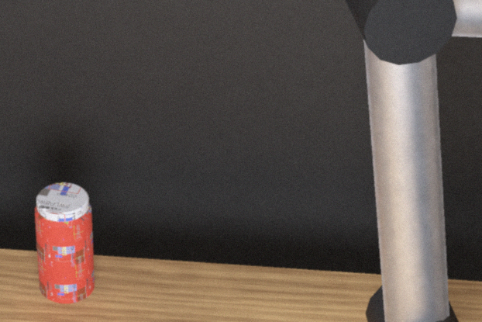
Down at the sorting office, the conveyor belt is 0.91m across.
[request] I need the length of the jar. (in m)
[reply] Approximately 0.16m
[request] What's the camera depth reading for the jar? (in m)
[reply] Approximately 3.18m
